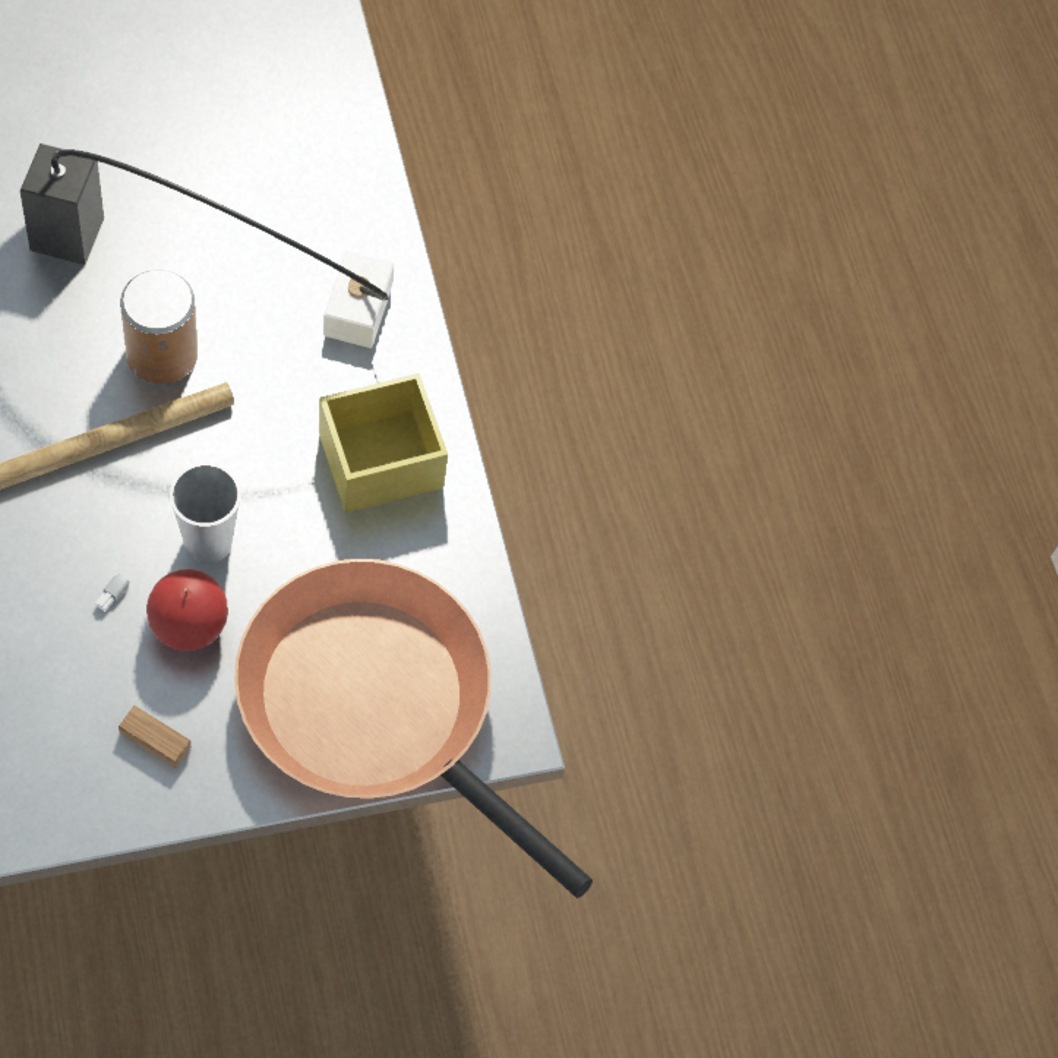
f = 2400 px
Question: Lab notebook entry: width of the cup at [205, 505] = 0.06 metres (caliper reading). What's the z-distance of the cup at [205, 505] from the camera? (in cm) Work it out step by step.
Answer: True size: about 6.0 cm (from the question)
Opposite edges: (174, 512), (237, 512)
Apparent size = 237 - 174 = 63 px
Distance = focal length * true size / apparent size = 2400 * 6.0 / 63 = 228.6 cm
